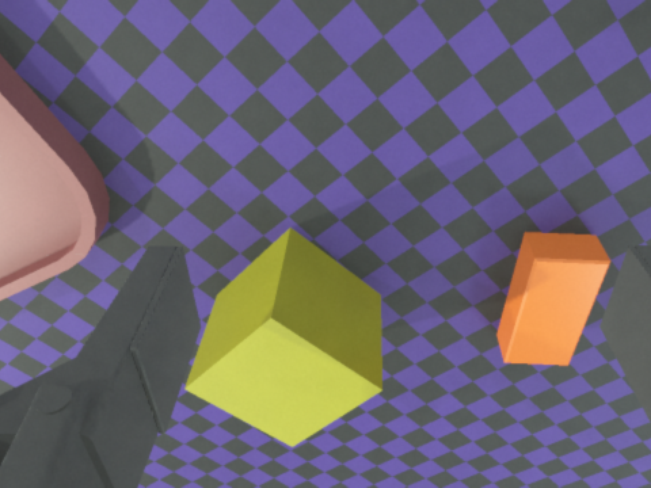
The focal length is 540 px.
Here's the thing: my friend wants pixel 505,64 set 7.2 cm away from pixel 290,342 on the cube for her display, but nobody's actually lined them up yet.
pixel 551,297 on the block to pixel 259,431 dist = 14.2 cm
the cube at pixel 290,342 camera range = 14.3 cm
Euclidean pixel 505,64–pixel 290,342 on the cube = 9.2 cm
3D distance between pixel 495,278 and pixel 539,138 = 5.1 cm
